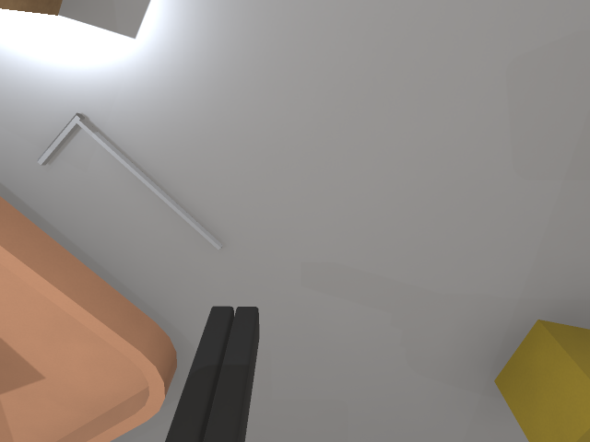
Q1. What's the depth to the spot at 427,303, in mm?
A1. About 157 mm.

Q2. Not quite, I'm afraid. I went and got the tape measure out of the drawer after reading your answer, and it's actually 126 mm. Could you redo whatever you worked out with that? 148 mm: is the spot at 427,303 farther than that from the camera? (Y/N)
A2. N.

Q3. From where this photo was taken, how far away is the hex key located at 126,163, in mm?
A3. About 102 mm.

